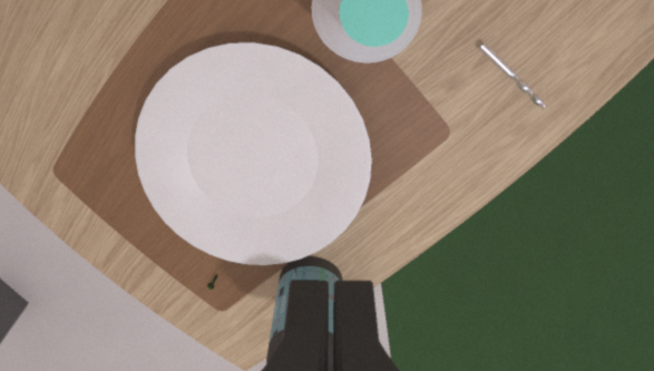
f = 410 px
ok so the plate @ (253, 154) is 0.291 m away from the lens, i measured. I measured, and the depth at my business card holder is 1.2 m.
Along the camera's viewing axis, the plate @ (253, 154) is 0.291 m out.
